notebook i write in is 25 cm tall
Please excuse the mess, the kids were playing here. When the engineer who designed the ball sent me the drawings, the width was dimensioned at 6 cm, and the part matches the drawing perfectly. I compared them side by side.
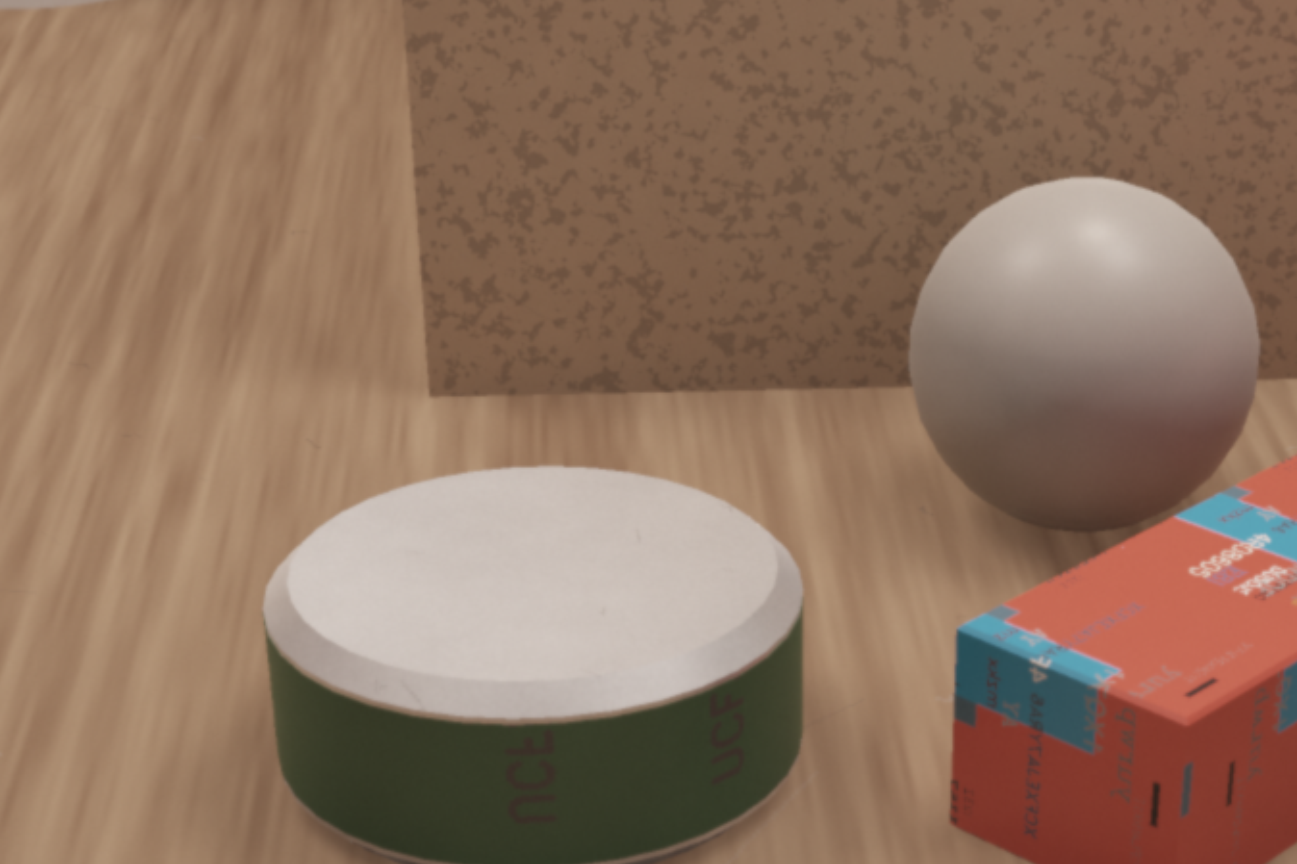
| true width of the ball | 6 cm. |
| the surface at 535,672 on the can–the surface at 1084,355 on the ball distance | 13 cm. |
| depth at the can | 39 cm. |
